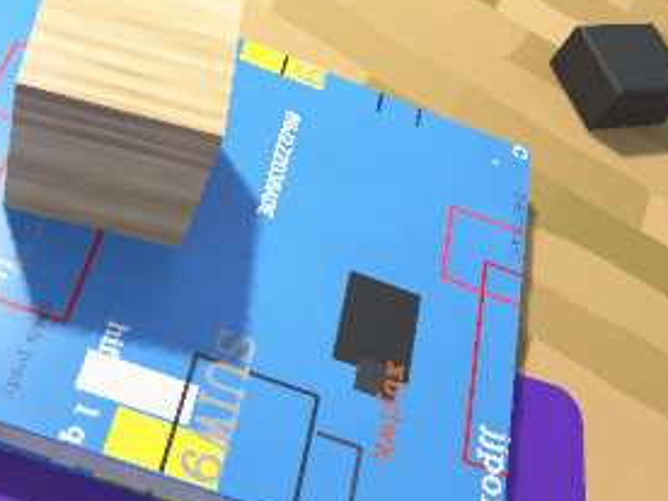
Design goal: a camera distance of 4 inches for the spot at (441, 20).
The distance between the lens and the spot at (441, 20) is 15 inches.
